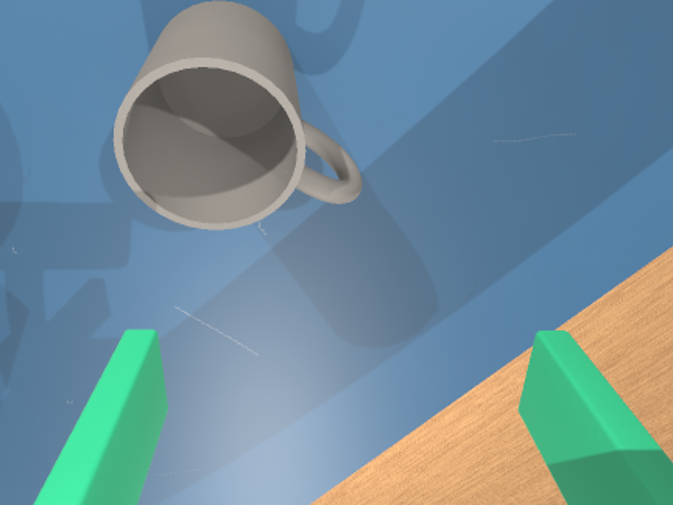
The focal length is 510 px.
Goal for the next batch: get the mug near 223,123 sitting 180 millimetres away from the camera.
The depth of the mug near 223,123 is 249 millimetres.
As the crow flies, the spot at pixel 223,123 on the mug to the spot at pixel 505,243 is 186 millimetres.
